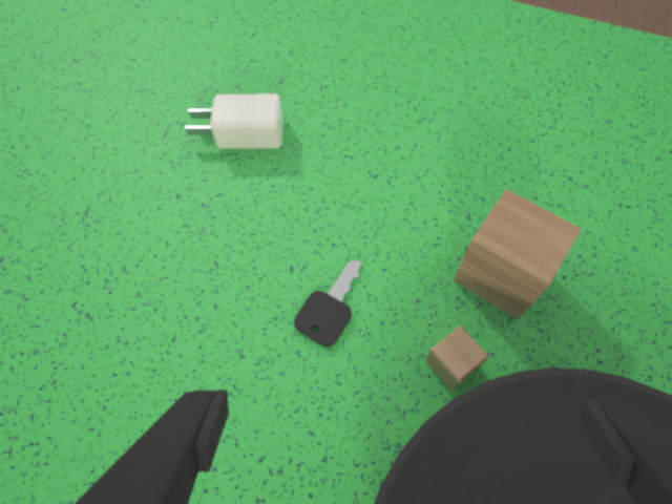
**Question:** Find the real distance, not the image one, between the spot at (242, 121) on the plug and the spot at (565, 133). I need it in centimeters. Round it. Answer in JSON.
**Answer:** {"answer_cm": 19}

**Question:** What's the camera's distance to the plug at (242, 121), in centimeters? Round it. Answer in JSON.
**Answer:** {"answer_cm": 28}

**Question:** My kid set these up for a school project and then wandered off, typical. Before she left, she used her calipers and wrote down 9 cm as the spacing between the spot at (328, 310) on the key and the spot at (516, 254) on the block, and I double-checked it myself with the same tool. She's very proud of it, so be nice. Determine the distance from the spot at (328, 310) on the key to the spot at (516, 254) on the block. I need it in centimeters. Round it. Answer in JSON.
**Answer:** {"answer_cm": 9}

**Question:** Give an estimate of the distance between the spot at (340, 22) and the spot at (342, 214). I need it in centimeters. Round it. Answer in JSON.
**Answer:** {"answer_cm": 15}

